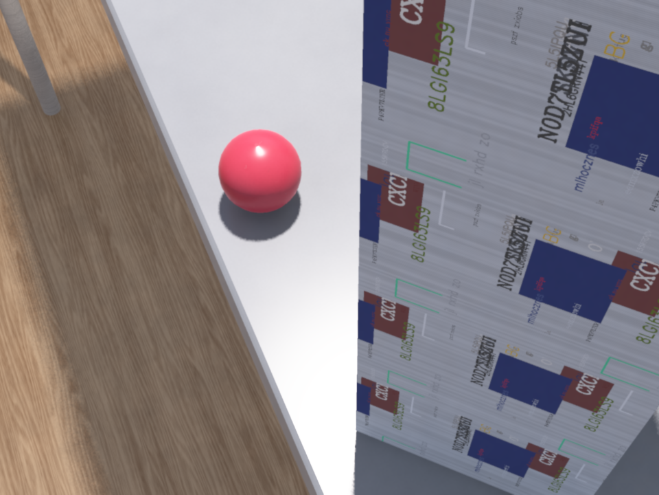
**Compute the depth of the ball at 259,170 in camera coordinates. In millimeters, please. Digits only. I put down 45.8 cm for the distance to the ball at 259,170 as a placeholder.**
333

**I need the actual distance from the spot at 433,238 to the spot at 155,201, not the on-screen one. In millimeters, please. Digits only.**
1269

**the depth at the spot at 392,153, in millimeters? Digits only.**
178

